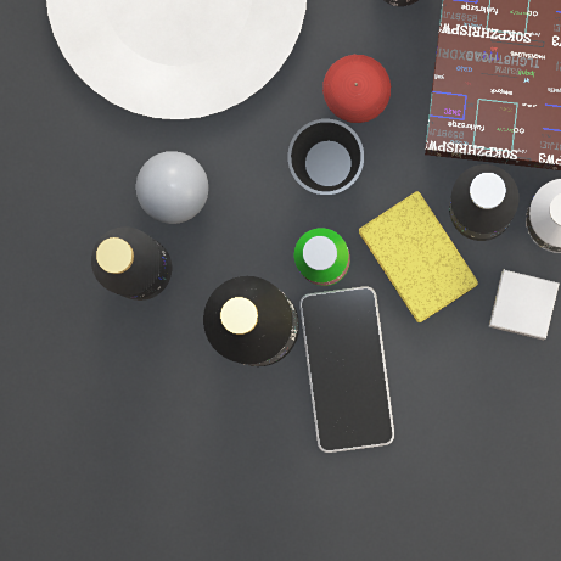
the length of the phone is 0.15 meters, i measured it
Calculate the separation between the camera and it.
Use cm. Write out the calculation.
Real span = 15.0 cm (from the question)
Opposite edges: (336, 290), (357, 448)
Span in pixels = √((357 - 336)² + (448 - 290)²) = 159 px
Focal length ≈ 2860 px
Depth = focal length × real span / span in pixels = 2860 × 15.0 / 159 = 269.8 cm
